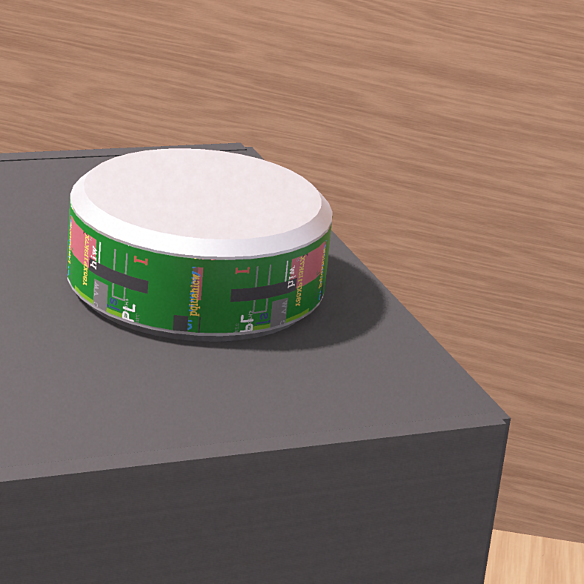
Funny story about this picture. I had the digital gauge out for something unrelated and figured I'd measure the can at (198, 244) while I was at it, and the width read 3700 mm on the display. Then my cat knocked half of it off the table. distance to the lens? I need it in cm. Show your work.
3700 mm can't be right, so I'll go by the picture.
Real span ≈ 8.3 cm
Opposite edges: (68, 234), (327, 255)
Apparent span = √((327 - 68)² + (255 - 234)²) = 260 px
Focal length ≈ 1840 px
Distance = focal length × real span / apparent span = 1840 × 8.3 / 260 = 58.7 cm
